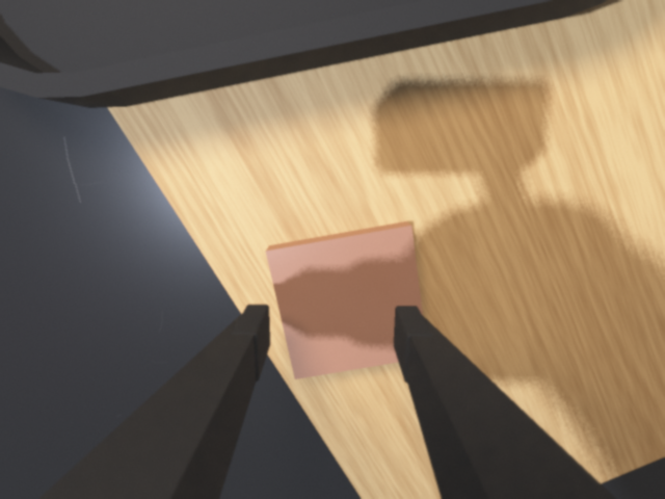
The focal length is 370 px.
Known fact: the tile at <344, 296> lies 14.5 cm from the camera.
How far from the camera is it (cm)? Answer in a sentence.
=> It's 14.5 centimetres away.
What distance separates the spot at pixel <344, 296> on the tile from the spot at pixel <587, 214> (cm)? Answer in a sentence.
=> It comes to 10.1 centimetres.
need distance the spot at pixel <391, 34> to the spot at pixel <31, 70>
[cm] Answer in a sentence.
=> It comes to 11.7 centimetres.
